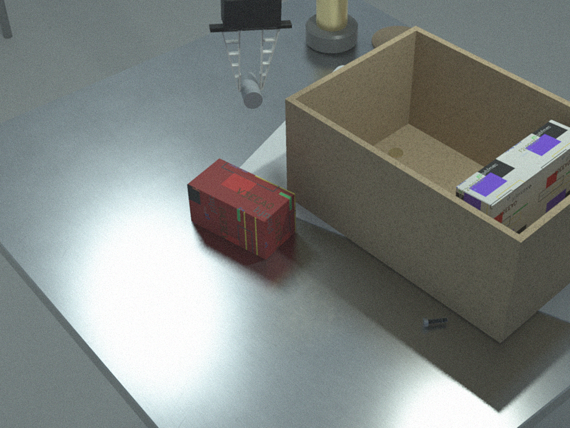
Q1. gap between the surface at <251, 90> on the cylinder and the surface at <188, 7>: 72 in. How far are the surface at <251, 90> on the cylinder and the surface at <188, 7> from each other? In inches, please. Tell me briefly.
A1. The surface at <251, 90> on the cylinder and the surface at <188, 7> are 72 in apart.

